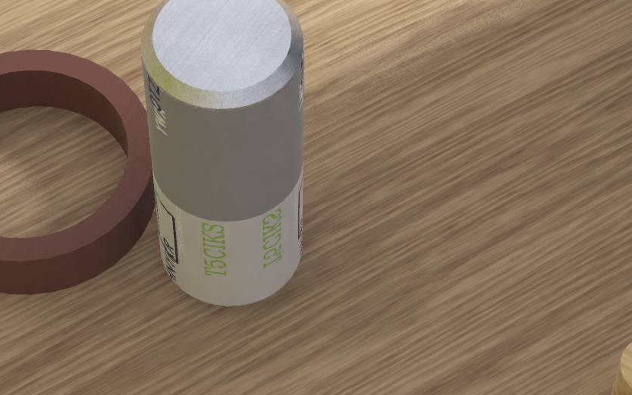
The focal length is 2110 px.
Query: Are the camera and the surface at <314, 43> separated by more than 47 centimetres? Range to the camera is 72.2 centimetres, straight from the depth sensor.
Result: yes
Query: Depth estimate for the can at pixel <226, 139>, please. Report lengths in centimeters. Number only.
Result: 58.3
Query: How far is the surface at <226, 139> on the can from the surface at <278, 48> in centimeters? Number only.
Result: 2.9
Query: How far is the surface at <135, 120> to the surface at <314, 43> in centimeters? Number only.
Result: 7.7
